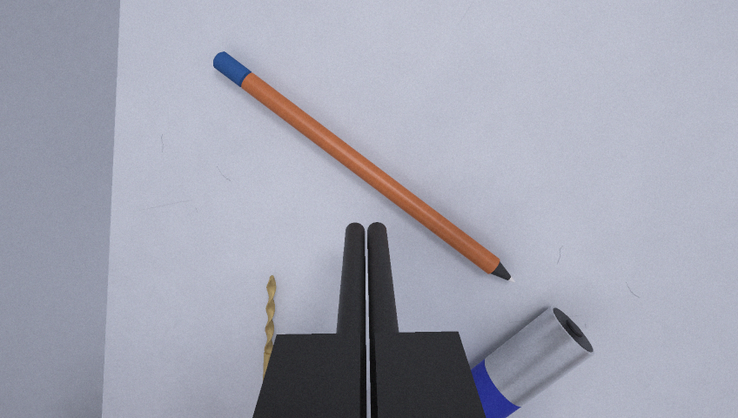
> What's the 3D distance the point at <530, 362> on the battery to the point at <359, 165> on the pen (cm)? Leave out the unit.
9.3
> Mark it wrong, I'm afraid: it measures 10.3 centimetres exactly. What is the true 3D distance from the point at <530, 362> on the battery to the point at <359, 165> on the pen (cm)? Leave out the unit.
10.3
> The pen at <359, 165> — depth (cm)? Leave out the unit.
18.4
